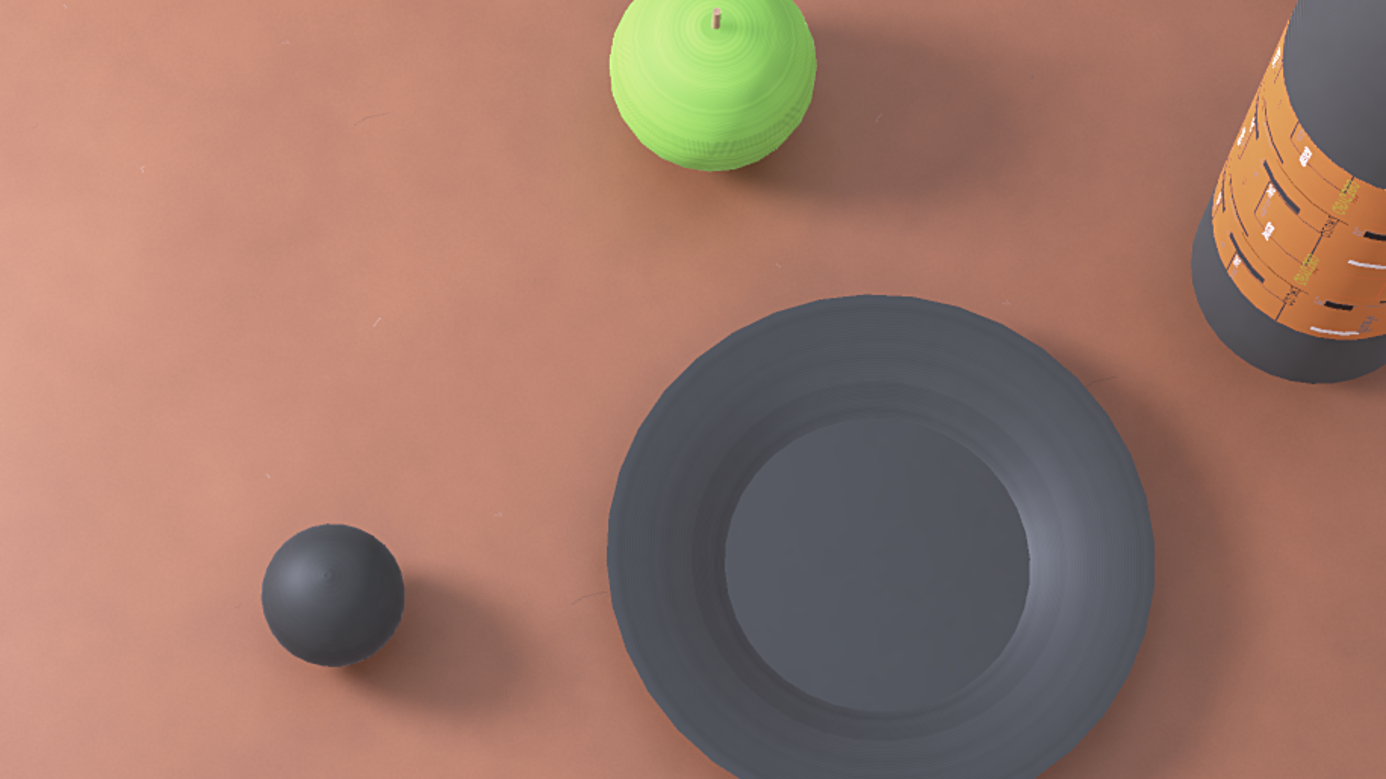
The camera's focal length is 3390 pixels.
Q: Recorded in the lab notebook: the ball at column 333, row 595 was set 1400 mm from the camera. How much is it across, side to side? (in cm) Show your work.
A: Depth = 140.0 cm (as stated)
Opposite edges: (262, 595), (404, 595)
Apparent size = 404 − 262 = 142 px
Real size = depth × apparent size ÷ focal length = 140.0 × 142 ÷ 3390 = 5.9 cm
